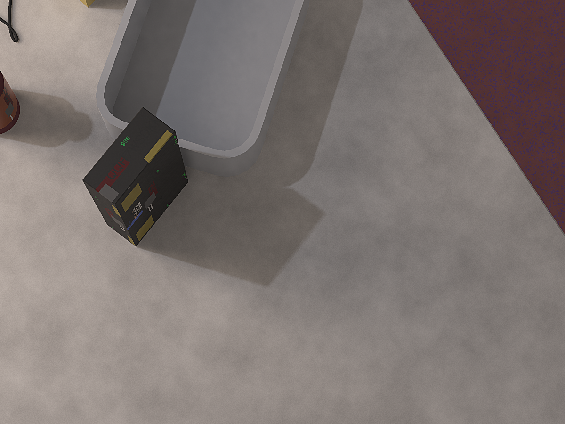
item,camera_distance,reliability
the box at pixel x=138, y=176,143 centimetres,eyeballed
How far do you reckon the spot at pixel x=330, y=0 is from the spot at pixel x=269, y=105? 17 centimetres
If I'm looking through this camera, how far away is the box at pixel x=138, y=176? 122 centimetres
